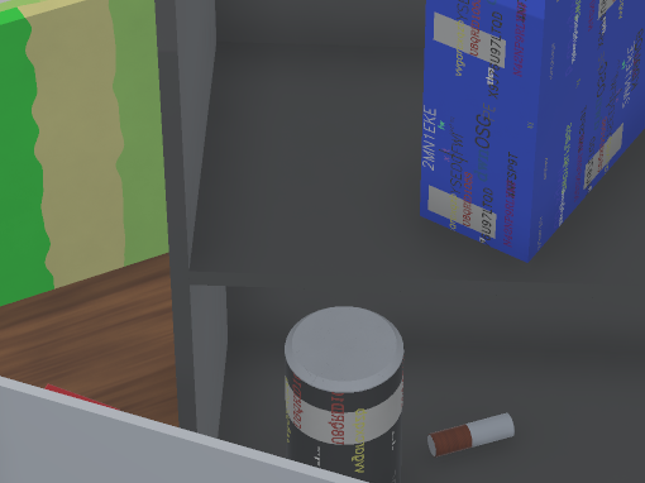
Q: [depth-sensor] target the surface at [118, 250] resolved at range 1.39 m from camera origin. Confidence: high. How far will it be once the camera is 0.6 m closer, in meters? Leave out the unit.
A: 0.79
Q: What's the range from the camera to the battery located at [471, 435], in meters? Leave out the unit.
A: 1.2
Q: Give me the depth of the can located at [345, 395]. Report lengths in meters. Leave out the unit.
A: 1.11
